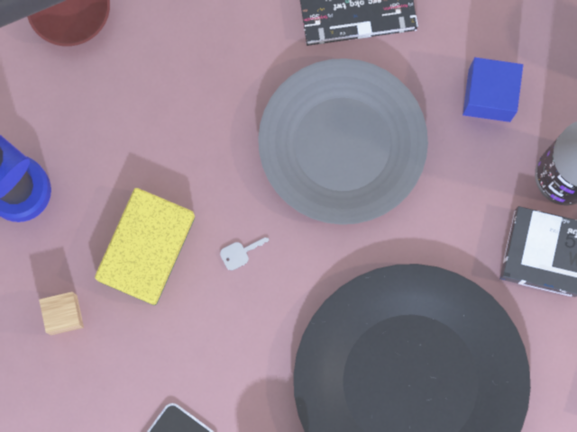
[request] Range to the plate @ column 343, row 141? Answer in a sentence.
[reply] In camera coordinates, the plate @ column 343, row 141 has a depth of 5.4 feet.
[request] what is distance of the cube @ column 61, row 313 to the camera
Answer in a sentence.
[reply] The scene depth at the cube @ column 61, row 313 is 5.2 feet.
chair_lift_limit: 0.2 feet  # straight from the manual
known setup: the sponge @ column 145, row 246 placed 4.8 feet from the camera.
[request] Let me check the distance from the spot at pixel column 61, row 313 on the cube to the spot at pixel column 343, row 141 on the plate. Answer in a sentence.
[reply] As the crow flies, the spot at pixel column 61, row 313 on the cube to the spot at pixel column 343, row 141 on the plate is 1.1 feet.
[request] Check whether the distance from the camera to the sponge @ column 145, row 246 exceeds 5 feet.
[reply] no
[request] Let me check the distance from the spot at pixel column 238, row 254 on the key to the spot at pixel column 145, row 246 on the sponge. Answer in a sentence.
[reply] Going straight from the spot at pixel column 238, row 254 on the key to the spot at pixel column 145, row 246 on the sponge covers 0.3 feet.
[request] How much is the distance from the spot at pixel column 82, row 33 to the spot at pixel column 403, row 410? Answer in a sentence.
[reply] As the crow flies, the spot at pixel column 82, row 33 to the spot at pixel column 403, row 410 is 1.6 feet.
